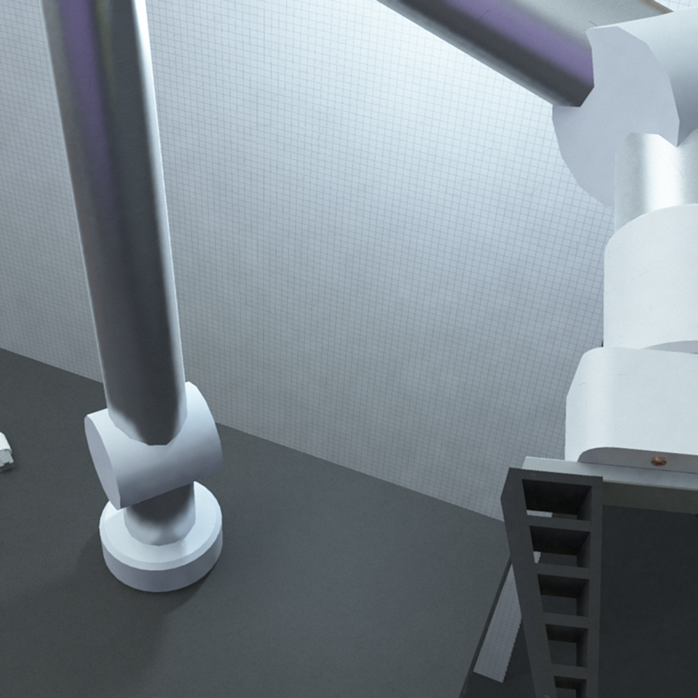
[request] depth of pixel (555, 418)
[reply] 121.5 centimeters
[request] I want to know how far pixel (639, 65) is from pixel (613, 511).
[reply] 157.5 centimeters
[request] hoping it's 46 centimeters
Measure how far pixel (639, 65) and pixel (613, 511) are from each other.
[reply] 157.5 centimeters
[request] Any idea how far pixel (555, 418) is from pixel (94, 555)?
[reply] 60.9 centimeters
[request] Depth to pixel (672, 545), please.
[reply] 180.5 centimeters
